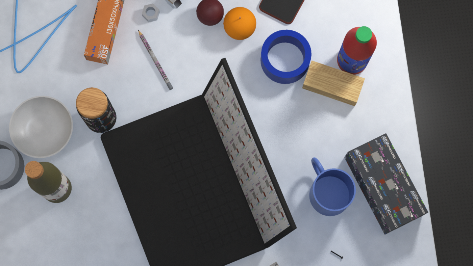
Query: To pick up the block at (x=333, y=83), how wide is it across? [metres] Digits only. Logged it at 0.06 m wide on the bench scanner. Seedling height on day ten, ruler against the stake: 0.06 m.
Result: 0.06
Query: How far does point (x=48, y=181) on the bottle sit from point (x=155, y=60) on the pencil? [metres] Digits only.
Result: 0.37
